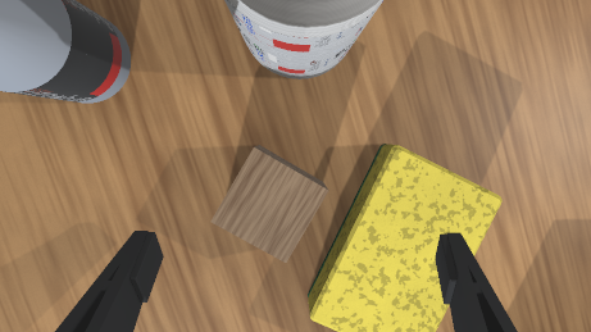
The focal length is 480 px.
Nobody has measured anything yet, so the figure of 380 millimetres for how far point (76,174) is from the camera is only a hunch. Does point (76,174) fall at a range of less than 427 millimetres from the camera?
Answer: Yes.
